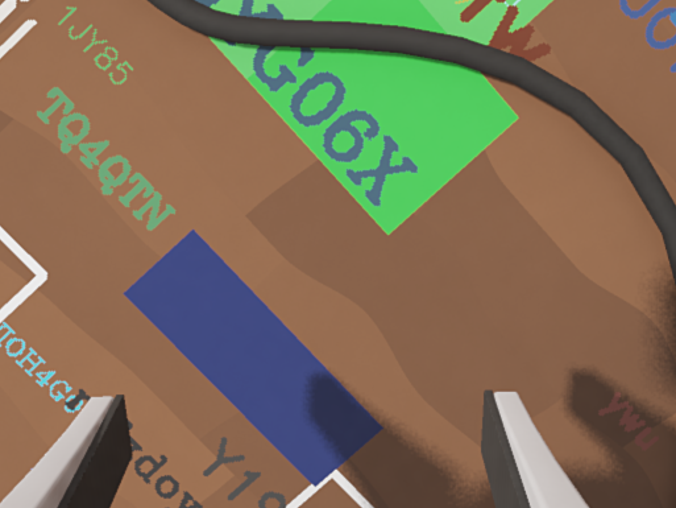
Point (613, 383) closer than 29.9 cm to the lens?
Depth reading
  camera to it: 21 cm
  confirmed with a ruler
Yes.
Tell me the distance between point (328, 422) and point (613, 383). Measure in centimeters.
8.1 cm.
